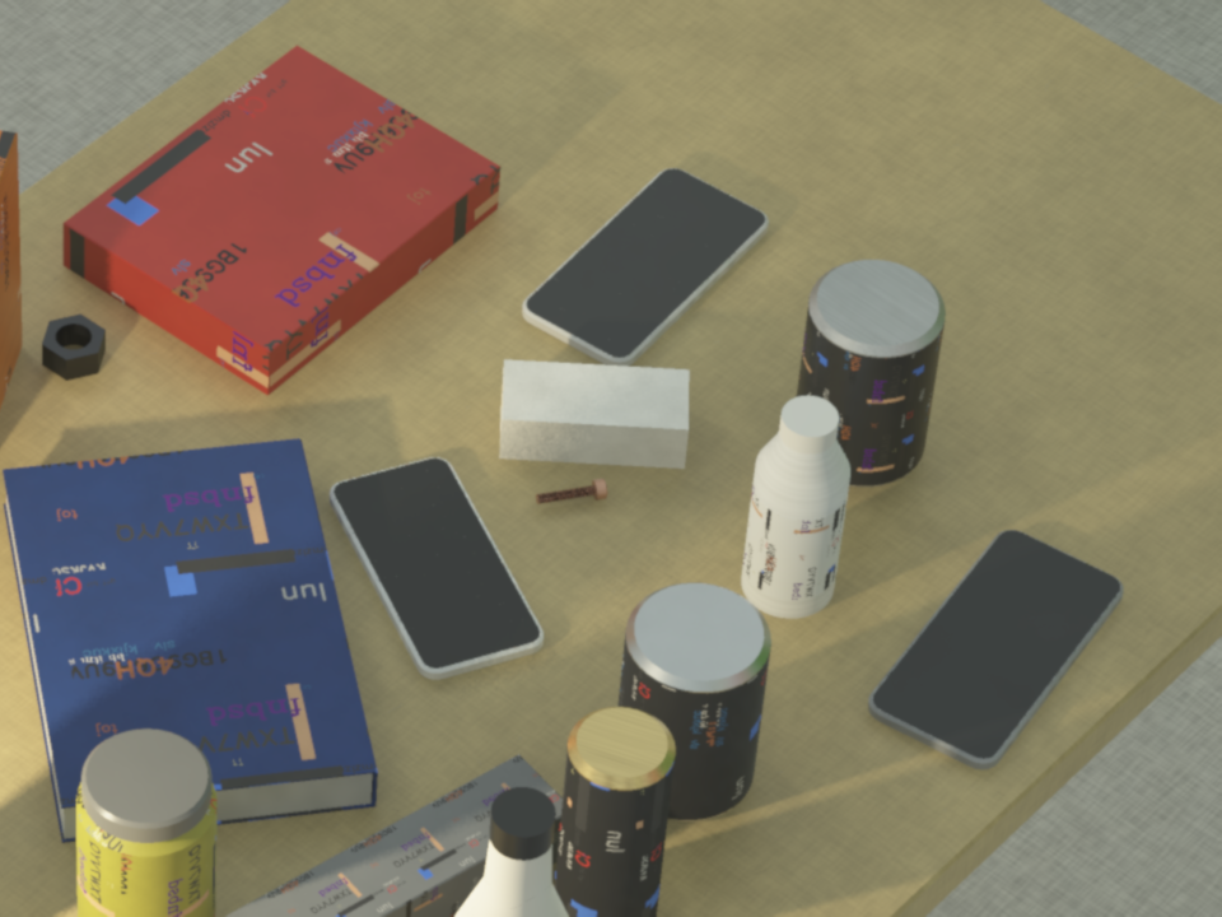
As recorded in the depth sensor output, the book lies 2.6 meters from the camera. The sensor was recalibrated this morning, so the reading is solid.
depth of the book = 2.6 meters
